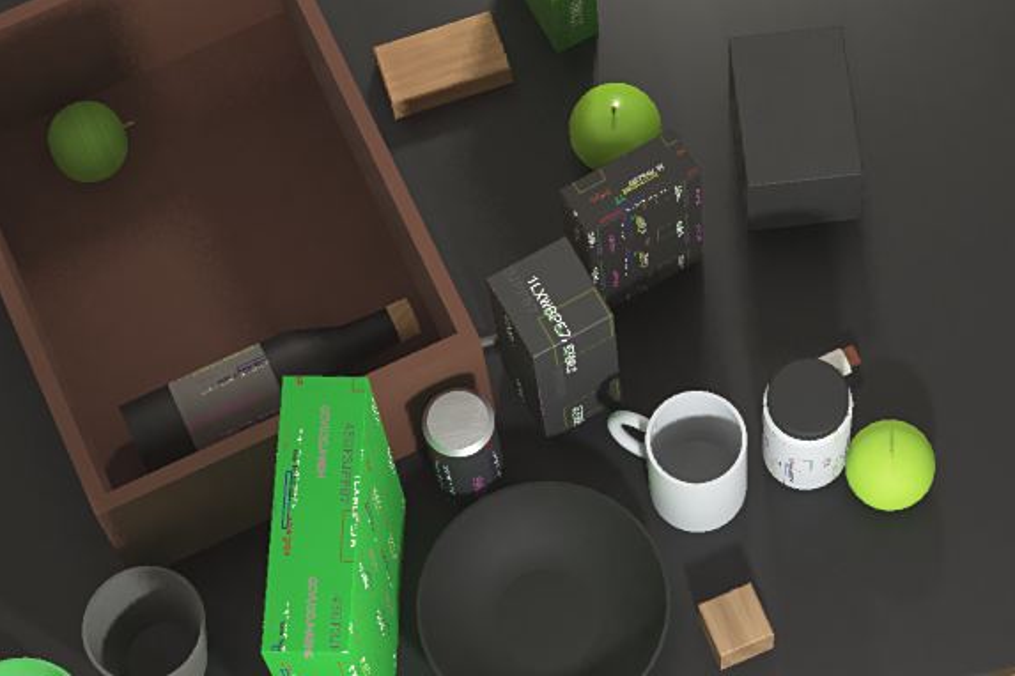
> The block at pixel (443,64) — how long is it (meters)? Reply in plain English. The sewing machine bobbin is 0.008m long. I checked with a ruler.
close to 0.1m
